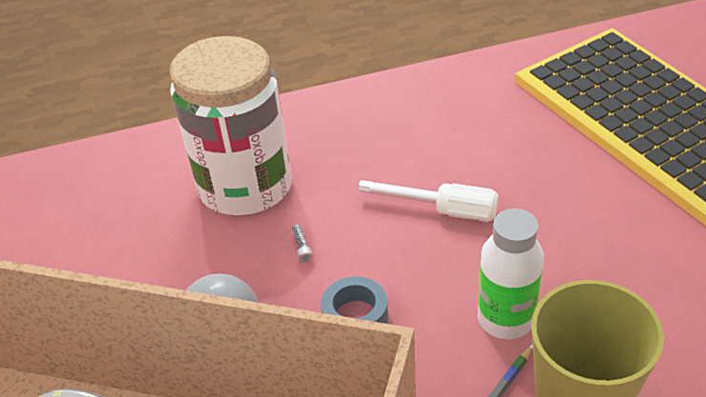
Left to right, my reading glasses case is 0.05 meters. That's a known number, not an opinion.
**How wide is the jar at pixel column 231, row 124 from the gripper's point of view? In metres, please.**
Just about 0.08 meters.

